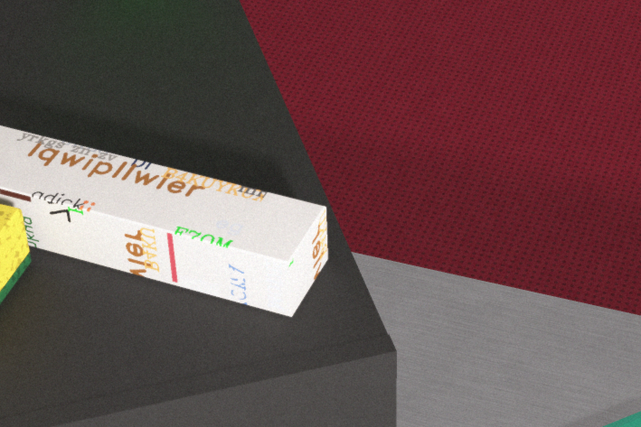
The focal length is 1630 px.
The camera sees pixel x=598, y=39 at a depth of 3.108 m.
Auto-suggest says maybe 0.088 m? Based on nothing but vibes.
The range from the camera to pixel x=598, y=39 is 3.108 m.
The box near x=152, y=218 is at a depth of 0.836 m.
